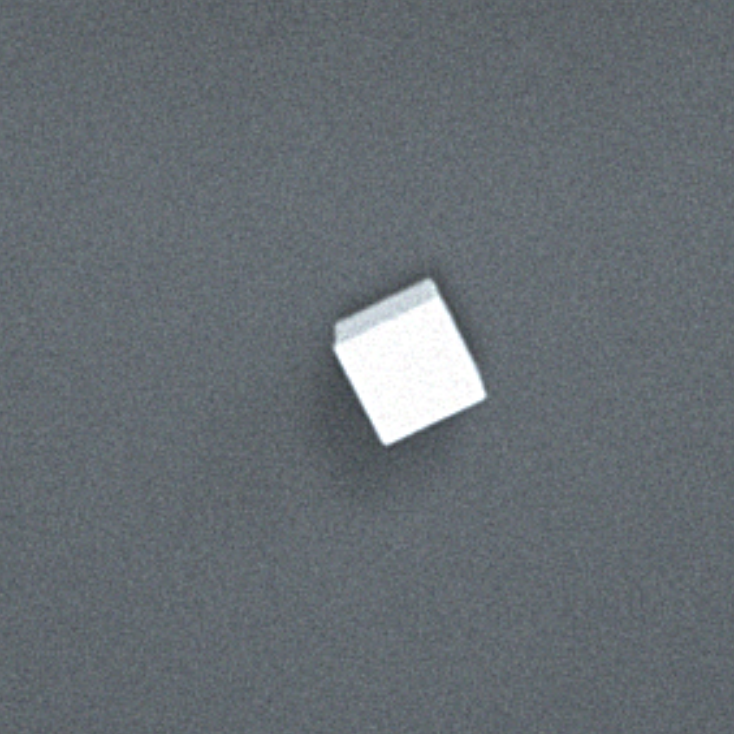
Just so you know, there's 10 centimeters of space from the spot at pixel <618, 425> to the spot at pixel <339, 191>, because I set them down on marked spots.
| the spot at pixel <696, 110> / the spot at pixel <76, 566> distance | 21.3 centimeters |
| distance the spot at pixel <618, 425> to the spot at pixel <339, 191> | 10 centimeters |
